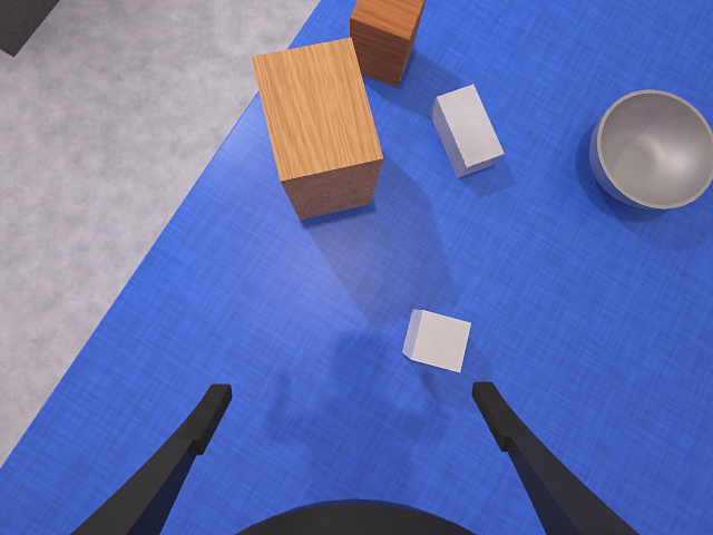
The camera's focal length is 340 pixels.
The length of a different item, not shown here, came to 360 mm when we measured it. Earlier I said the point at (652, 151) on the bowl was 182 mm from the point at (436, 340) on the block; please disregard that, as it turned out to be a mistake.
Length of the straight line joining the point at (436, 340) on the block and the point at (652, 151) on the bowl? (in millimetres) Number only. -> 259
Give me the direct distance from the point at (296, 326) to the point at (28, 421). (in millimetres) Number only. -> 1300
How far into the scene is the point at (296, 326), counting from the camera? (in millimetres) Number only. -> 268
